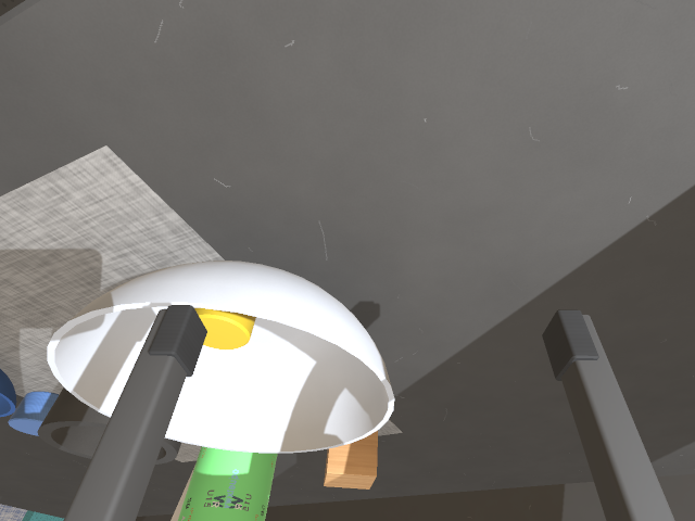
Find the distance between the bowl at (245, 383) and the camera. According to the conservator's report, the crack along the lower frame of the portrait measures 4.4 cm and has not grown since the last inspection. Somewhere near 28.1 cm.
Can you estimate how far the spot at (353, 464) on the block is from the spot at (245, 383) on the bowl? It's about 14.1 cm.
